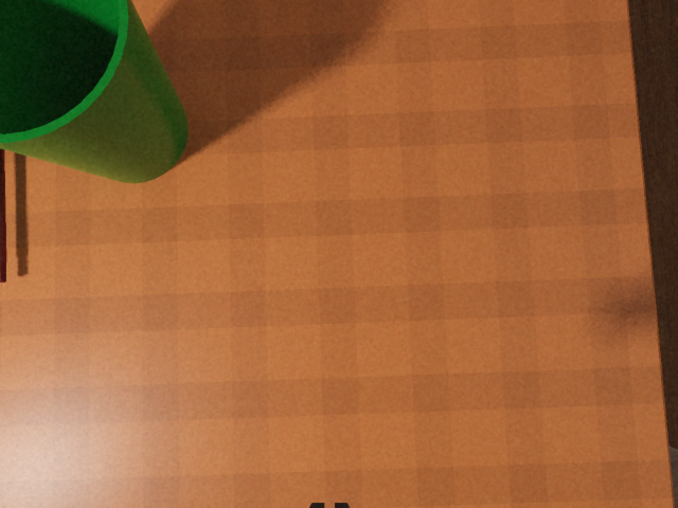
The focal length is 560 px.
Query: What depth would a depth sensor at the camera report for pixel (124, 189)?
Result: 29.9cm.
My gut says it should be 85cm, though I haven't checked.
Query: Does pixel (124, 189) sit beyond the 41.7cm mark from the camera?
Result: Nope.
